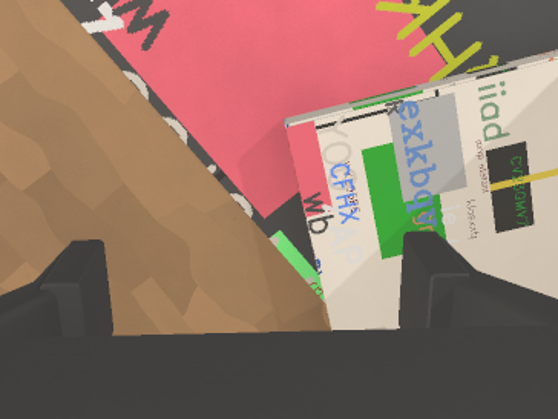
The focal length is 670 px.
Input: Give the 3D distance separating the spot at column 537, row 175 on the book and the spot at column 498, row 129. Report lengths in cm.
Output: Approx. 2.6 cm
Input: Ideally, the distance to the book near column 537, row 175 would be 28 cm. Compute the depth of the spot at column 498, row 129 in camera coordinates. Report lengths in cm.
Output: Approx. 26.8 cm
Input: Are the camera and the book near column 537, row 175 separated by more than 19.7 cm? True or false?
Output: True
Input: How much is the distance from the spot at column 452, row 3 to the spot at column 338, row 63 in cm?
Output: Approx. 4.9 cm
